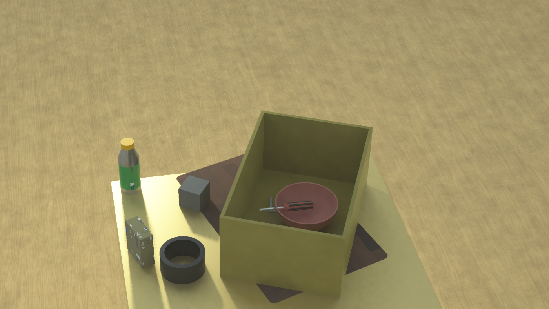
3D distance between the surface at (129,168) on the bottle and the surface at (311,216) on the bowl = 0.4 meters.
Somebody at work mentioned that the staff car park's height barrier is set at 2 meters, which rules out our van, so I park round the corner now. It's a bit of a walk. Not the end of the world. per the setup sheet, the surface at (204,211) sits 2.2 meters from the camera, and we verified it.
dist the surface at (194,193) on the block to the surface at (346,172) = 0.3 meters.
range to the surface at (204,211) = 2.2 meters.
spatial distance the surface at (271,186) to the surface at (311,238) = 0.4 meters.
